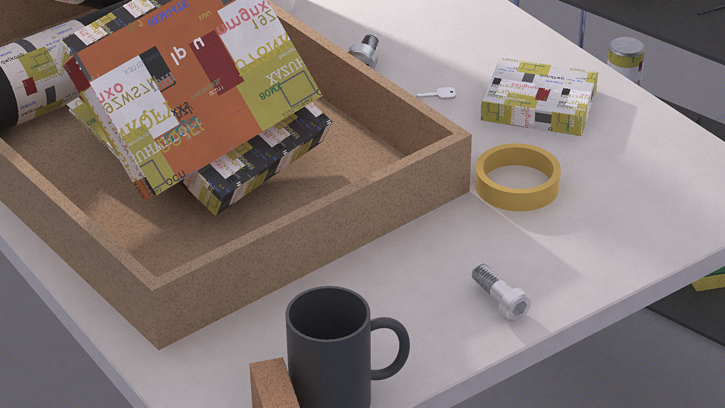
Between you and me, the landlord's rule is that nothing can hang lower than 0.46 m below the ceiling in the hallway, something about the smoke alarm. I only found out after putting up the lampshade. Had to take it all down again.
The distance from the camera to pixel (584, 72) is 1.92 m.
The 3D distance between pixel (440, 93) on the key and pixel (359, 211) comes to 0.3 m.
